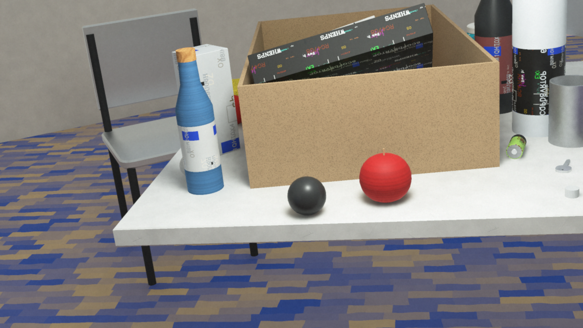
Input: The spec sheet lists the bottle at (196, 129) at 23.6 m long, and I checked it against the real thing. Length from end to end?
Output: About 23.6 cm, going by the photo. Is 23.6 m a typo?
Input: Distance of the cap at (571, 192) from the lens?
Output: approximately 104.9 cm
